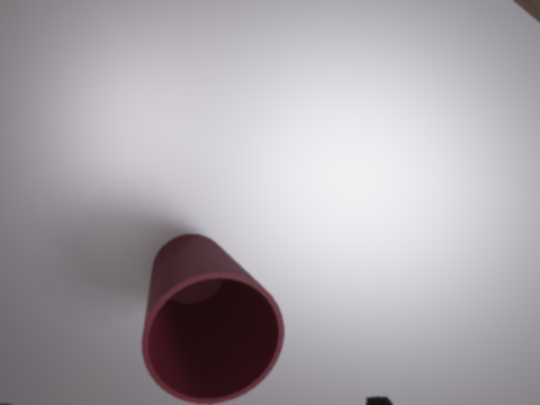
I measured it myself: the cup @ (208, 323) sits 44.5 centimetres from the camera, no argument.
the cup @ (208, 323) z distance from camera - 44.5 centimetres
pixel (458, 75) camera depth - 49.3 centimetres
